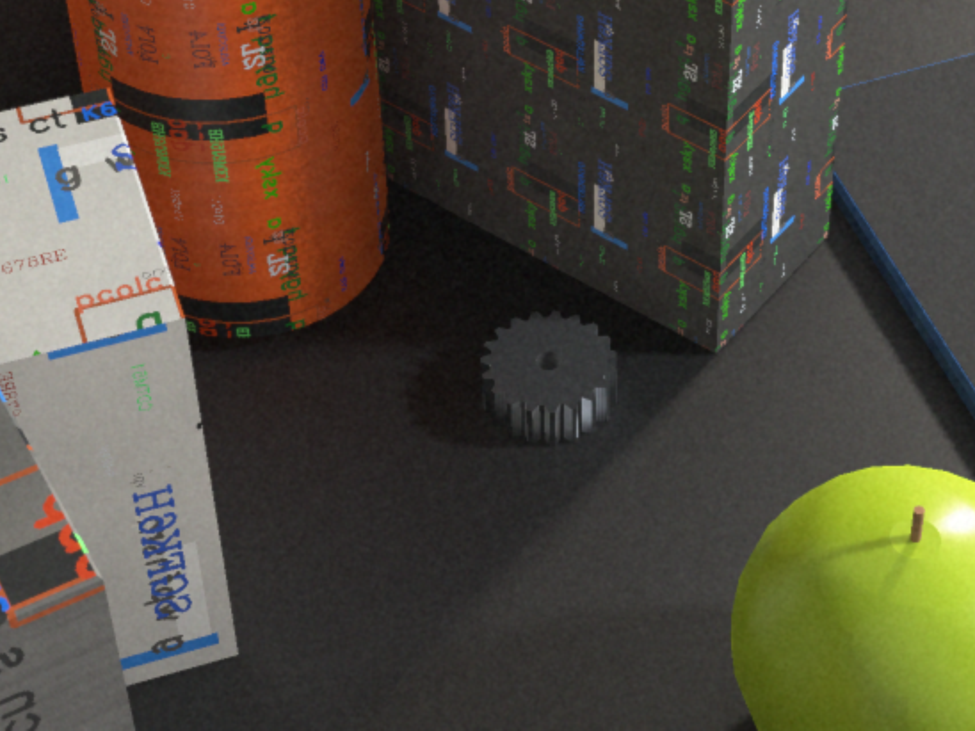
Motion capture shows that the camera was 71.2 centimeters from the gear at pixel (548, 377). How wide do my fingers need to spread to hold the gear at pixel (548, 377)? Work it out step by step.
Depth ≈ 71.2 cm (from the question)
Endpoints: (481, 378), (616, 378)
Apparent size = 616 - 481 = 135 px
Focal length ≈ 2630 px
Actual size = depth × apparent size / focal length = 71.2 × 135 / 2630 = 3.7 cm
